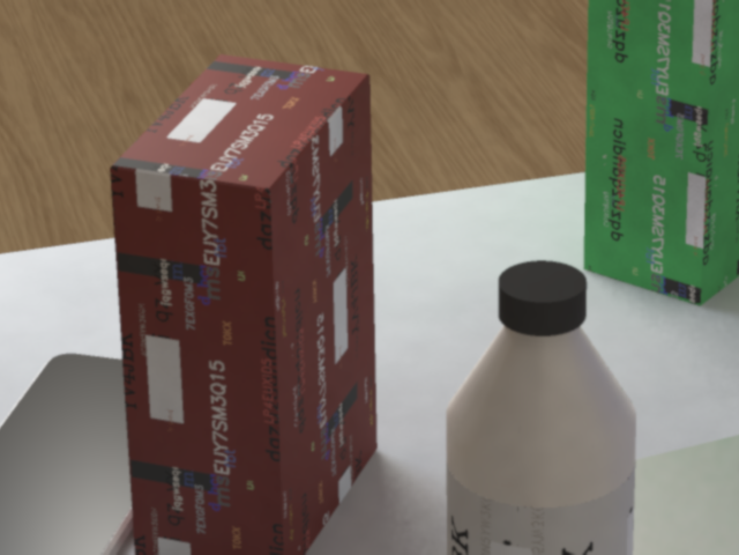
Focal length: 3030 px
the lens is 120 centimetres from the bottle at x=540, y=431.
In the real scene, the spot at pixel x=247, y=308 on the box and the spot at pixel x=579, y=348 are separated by 17.4 centimetres, point to point.
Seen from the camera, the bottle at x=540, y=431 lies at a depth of 120 centimetres.
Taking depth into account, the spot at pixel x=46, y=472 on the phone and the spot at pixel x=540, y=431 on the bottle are 33.6 centimetres apart.
